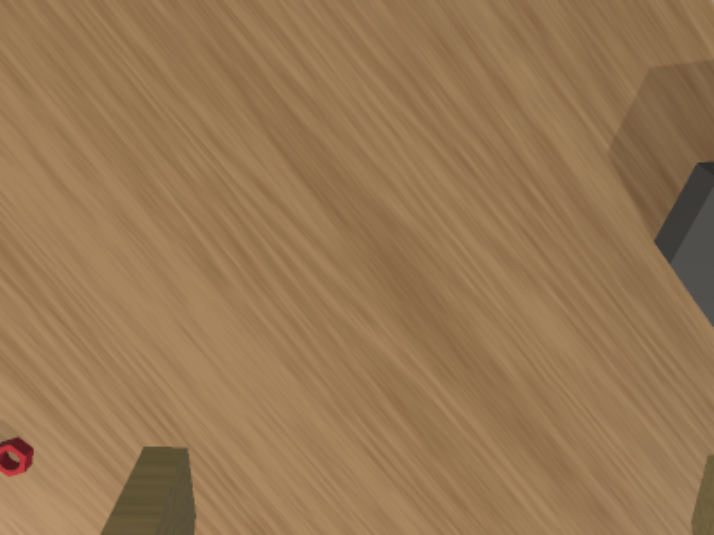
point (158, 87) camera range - 0.224 m.
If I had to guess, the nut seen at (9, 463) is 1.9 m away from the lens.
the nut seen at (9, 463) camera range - 0.262 m.
